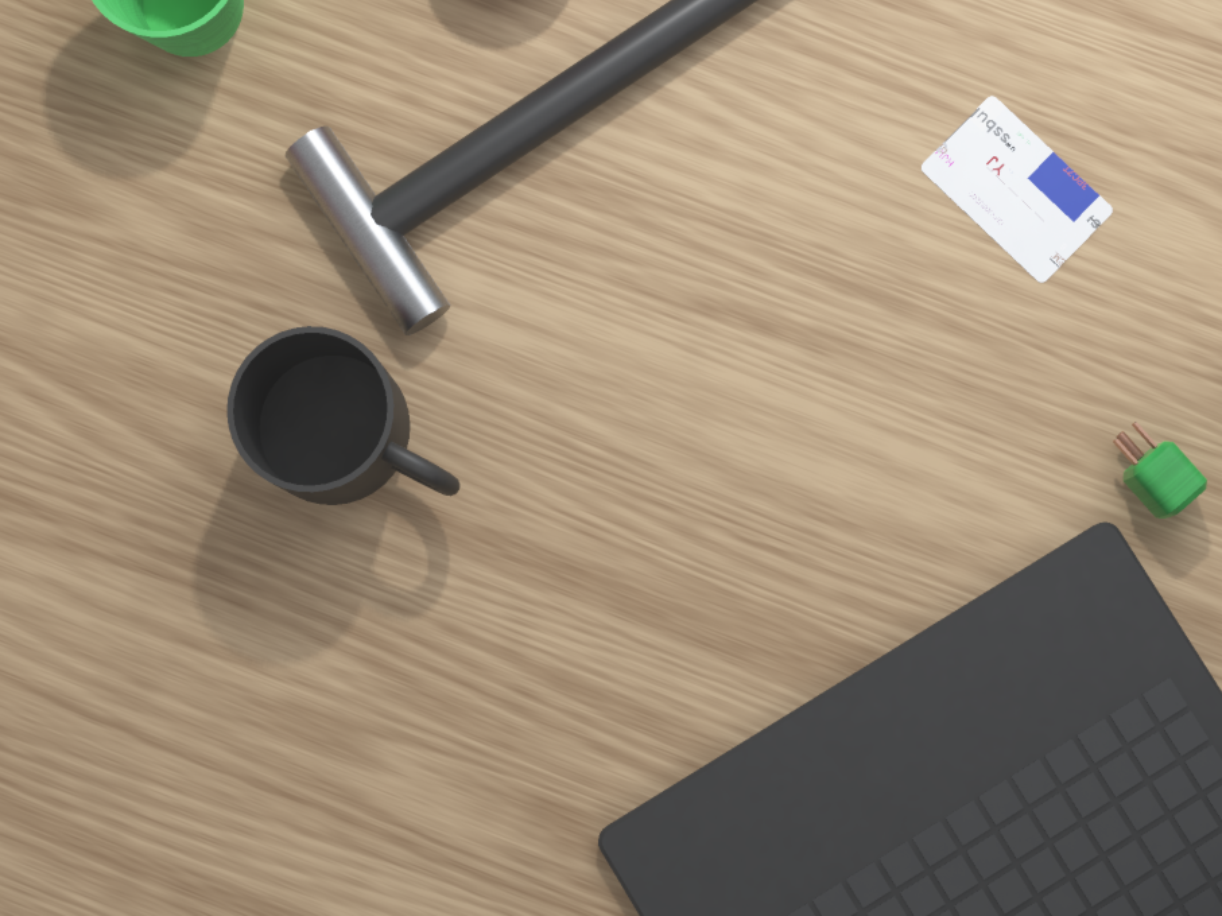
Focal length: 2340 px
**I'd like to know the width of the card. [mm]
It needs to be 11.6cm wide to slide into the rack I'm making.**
53

